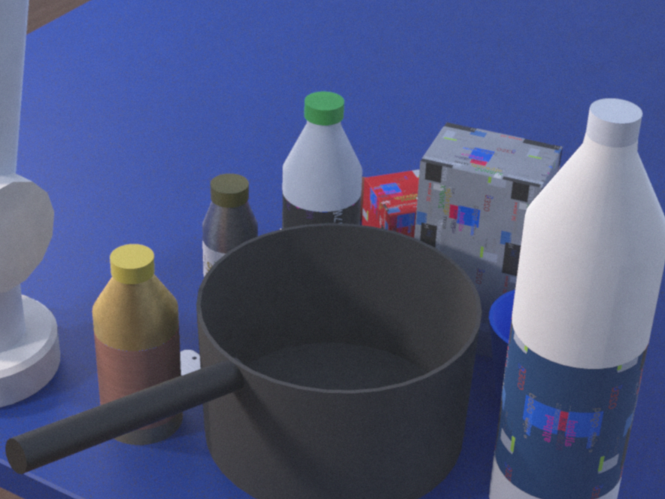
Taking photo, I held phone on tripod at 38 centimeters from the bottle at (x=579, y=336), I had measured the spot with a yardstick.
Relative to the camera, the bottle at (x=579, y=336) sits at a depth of 38 centimeters.
